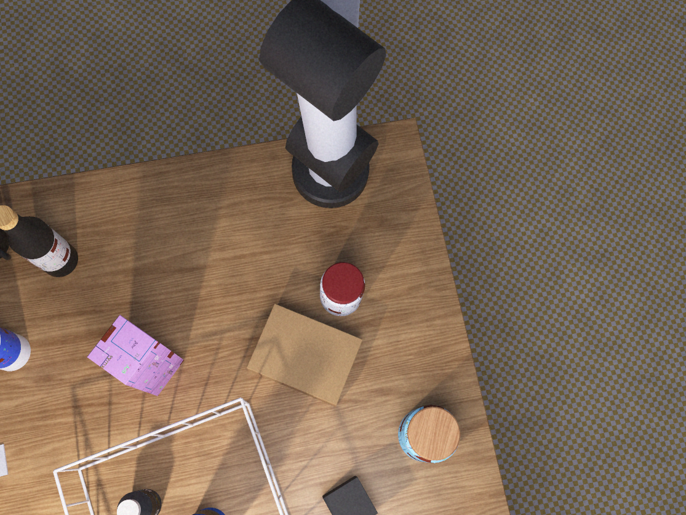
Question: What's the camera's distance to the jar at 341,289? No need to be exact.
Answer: 43 inches

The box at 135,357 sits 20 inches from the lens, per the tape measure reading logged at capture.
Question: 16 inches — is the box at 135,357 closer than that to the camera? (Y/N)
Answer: N

